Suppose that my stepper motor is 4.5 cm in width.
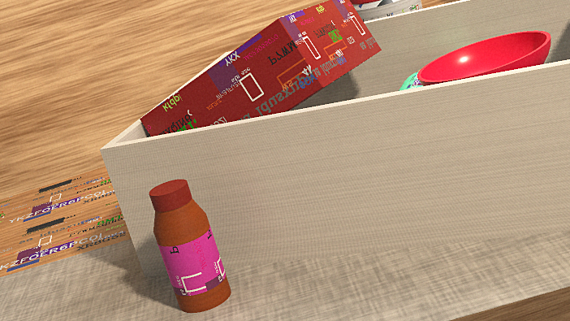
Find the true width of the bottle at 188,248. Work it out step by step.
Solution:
Depth ≈ 66.2 cm
Edges: (161, 254), (212, 237)
Size in pixels = sqrt((212 - 161)^2 + (254 - 237)^2) = 54 px
Focal length ≈ 880 px
True size = depth * size in pixels / focal length = 66.2 * 54 / 880 = 4.1 cm
